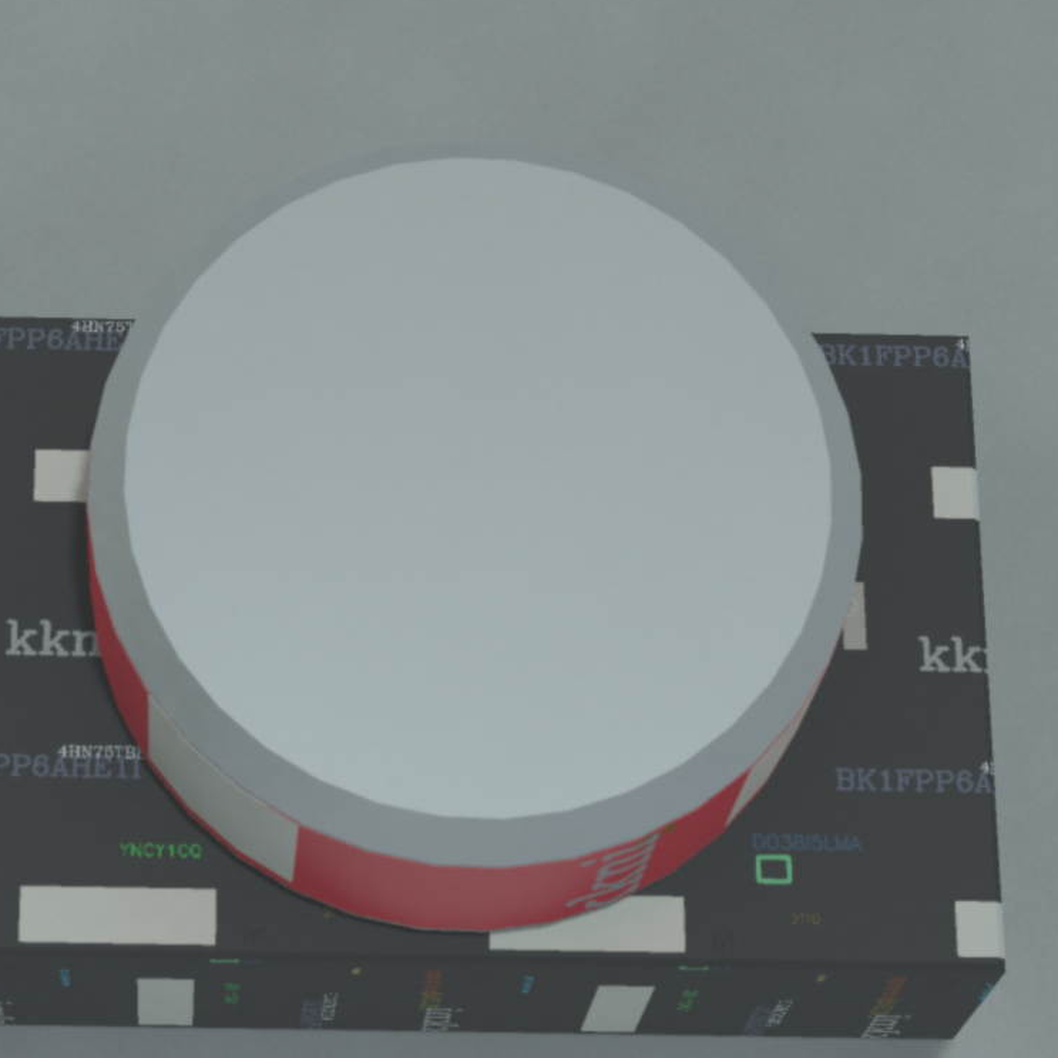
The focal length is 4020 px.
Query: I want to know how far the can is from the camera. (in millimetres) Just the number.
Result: 434
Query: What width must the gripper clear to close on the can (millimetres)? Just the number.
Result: 84
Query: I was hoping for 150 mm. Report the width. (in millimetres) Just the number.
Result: 84
